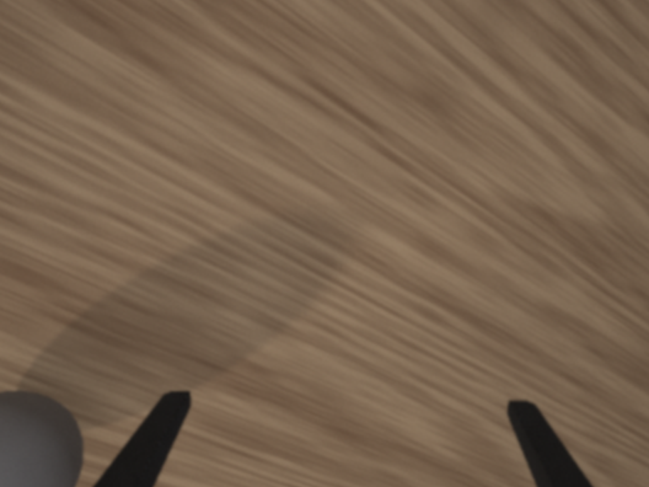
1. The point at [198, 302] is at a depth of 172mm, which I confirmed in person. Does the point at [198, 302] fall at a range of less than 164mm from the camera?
Nope
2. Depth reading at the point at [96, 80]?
The depth is 143mm.
